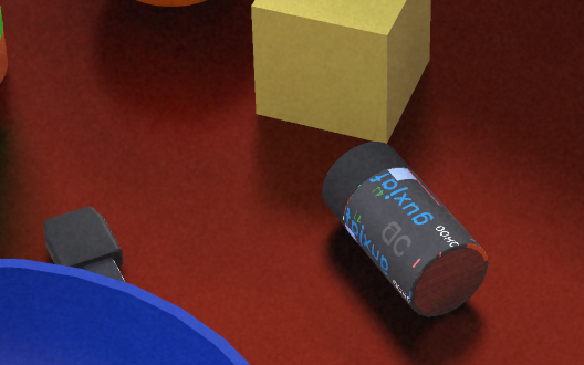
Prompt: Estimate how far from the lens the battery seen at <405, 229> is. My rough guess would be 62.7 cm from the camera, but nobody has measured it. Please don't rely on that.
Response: About 58.3 cm from the camera.

